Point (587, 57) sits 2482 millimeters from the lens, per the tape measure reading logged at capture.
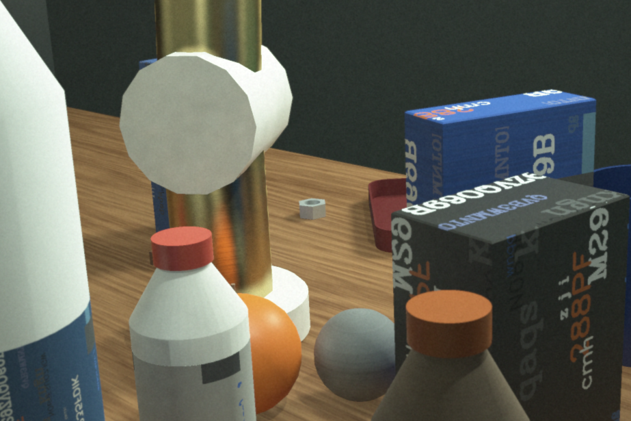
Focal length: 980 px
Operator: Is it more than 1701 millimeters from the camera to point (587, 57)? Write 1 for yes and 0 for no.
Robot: 1
